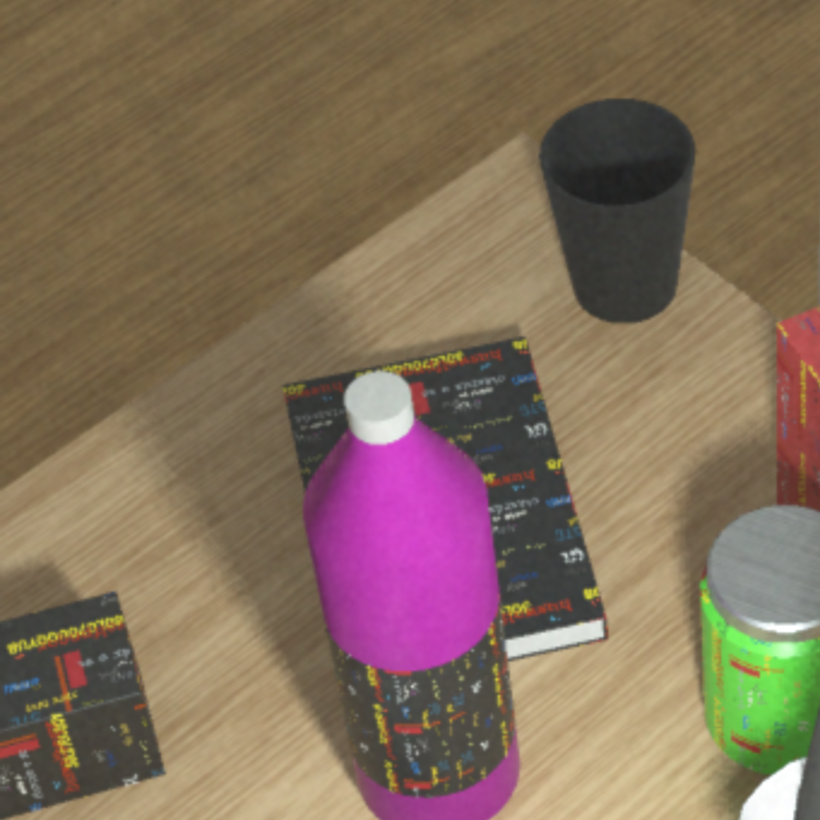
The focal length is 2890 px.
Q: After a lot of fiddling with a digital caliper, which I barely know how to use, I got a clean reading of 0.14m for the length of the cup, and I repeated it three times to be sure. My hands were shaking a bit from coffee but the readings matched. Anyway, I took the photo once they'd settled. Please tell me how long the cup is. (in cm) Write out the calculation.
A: Physical size = 14.0 cm (given)
Answer: 14.0 cm
